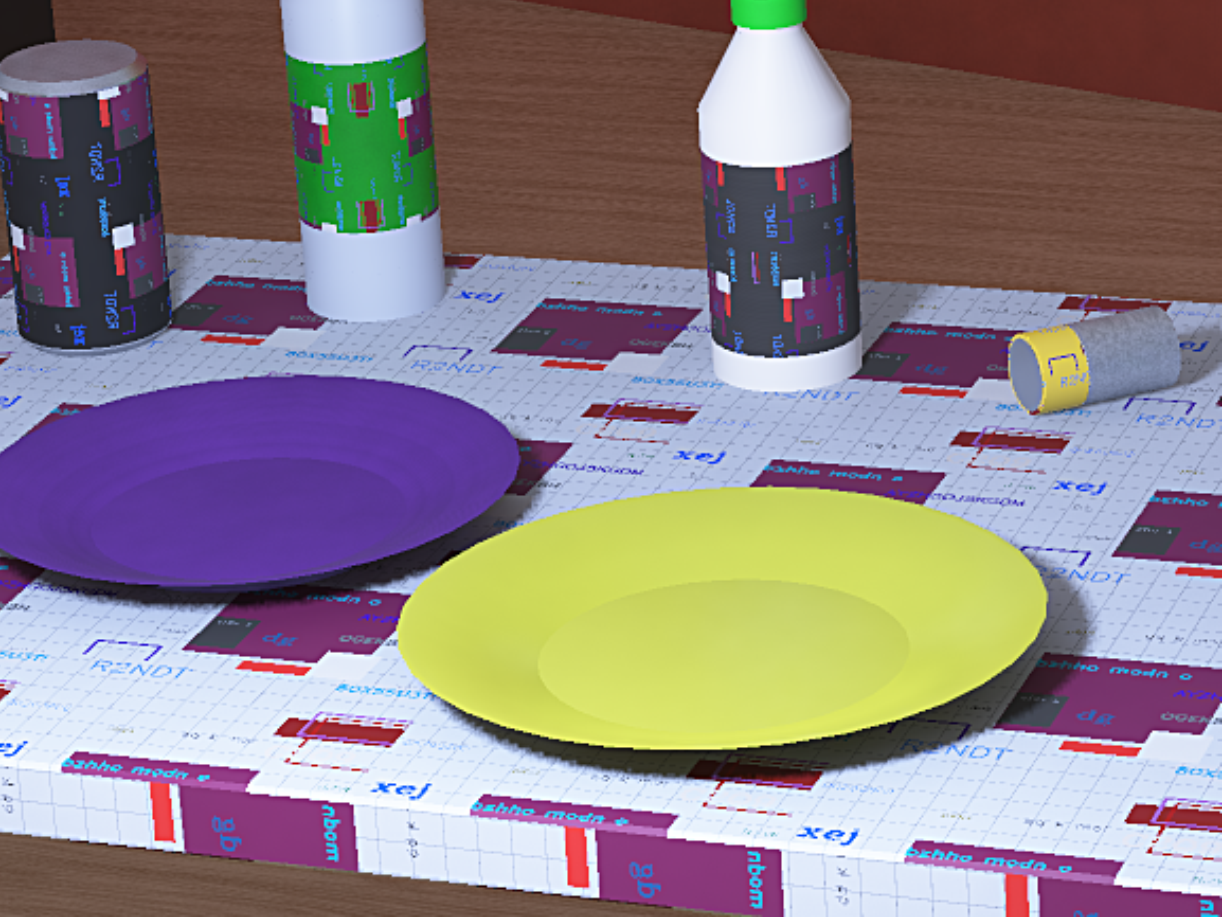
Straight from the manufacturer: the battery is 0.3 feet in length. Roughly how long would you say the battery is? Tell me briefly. The span of the battery along its longest direction is 0.3 feet.
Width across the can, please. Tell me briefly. The can has a width of 0.3 feet.
